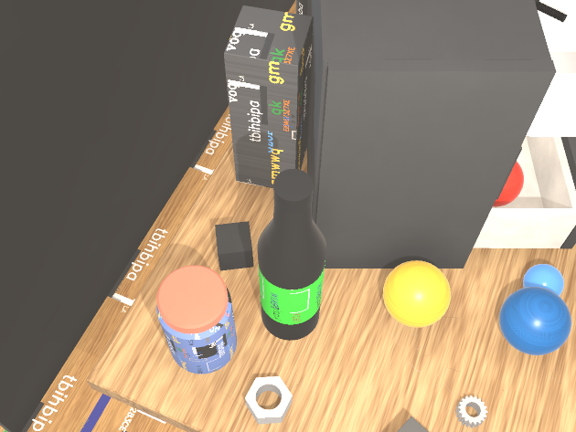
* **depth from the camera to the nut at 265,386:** 0.651 meters
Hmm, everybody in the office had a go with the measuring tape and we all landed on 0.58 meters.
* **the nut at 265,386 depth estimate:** 0.58 meters
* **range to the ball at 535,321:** 0.567 meters
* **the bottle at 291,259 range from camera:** 0.501 meters
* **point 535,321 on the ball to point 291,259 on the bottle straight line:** 0.221 meters
